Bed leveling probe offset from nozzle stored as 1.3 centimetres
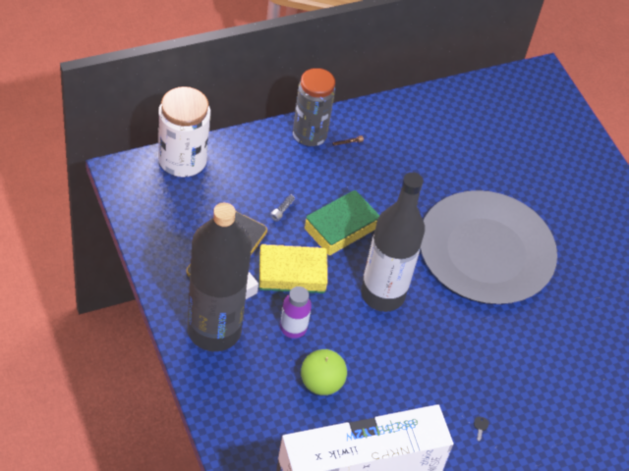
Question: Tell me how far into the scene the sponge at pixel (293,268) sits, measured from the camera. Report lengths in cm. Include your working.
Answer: True size ≈ 11.0 cm
Edge pixels: (260, 267), (326, 271)
Size in the image = √((326 − 260)² + (271 − 267)²) = 66 px
Focal length ≈ 1330 px
Distance = focal length × true size / size in the image = 1330 × 11.0 / 66 = 221.7 cm
